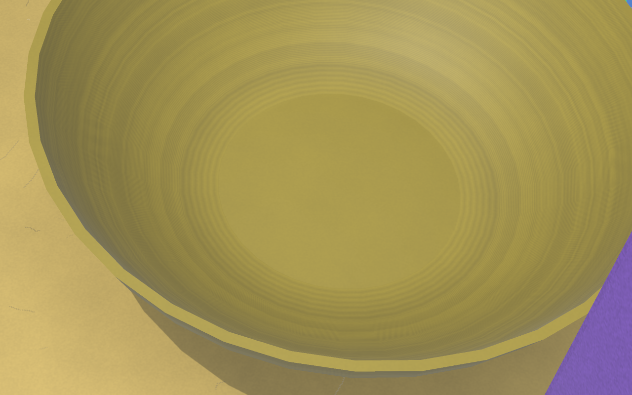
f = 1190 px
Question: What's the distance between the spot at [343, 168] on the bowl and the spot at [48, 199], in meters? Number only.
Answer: 0.094

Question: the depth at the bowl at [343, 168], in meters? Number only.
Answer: 0.385

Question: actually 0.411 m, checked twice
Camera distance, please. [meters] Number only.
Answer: 0.411

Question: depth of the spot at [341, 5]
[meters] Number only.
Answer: 0.437

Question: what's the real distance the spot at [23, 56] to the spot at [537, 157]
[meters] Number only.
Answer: 0.189

